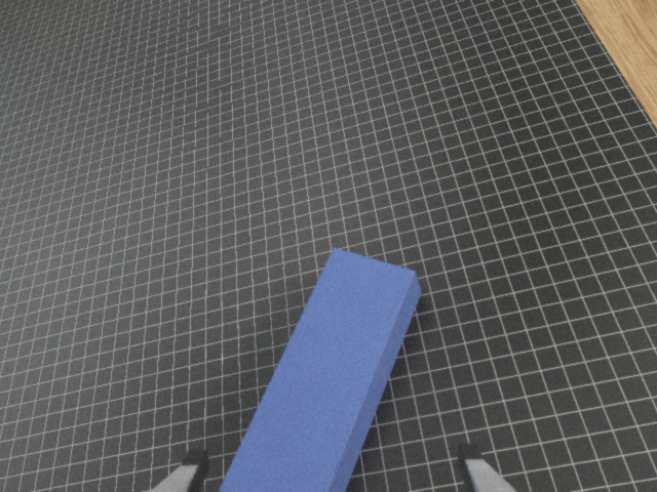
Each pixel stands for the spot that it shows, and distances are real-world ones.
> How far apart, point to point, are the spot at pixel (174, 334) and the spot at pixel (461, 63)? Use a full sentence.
In the real scene, the spot at pixel (174, 334) and the spot at pixel (461, 63) are separated by 29.2 centimeters, point to point.
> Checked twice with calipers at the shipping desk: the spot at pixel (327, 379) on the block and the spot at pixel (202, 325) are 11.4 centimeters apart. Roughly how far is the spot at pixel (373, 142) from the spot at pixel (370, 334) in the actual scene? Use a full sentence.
The Euclidean distance from the spot at pixel (373, 142) to the spot at pixel (370, 334) measures 16.1 centimeters.
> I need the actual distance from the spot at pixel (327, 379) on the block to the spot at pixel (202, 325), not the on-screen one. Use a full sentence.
The segment joining the spot at pixel (327, 379) on the block and the spot at pixel (202, 325) has a length of 11.4 centimeters.
